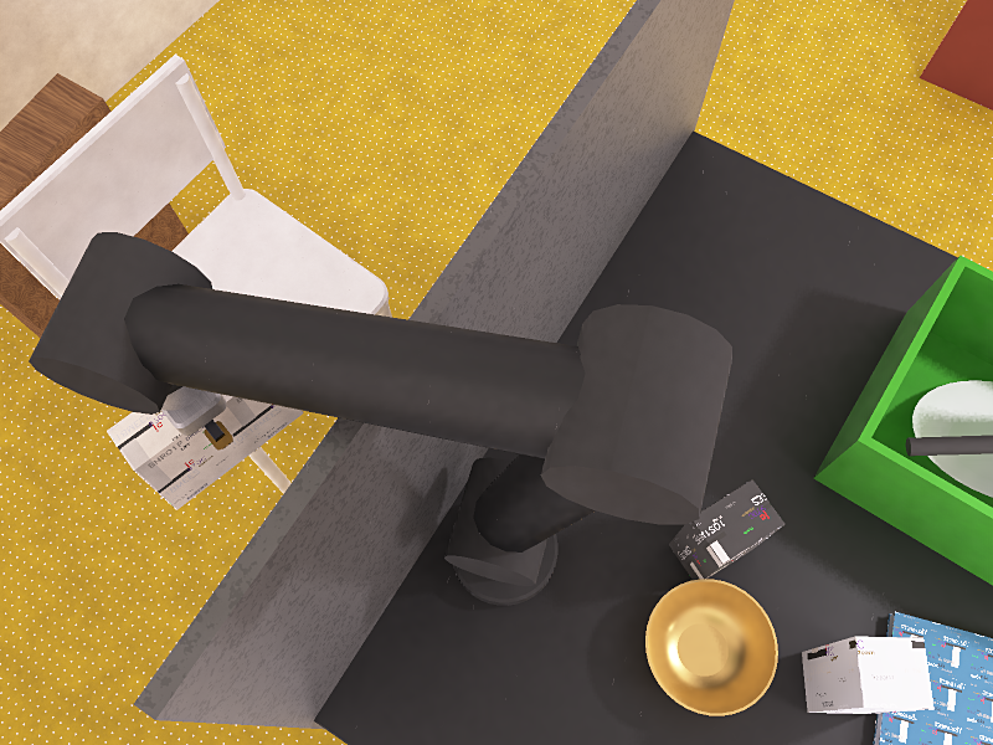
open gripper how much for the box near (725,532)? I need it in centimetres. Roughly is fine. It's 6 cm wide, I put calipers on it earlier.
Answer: 6 cm.
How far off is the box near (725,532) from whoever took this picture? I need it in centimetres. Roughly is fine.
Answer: 97 cm.
